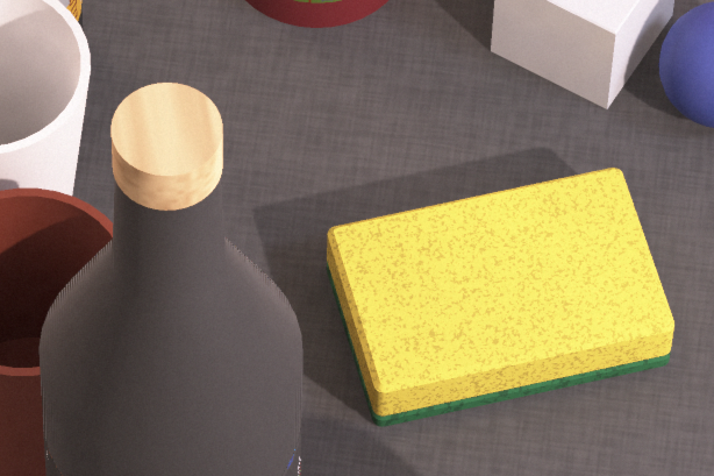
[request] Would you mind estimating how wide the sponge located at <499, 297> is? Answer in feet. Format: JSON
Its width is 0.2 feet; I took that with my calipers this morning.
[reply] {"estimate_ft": 0.2}
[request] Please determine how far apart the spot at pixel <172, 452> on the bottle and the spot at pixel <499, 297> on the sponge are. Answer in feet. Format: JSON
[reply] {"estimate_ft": 0.7}
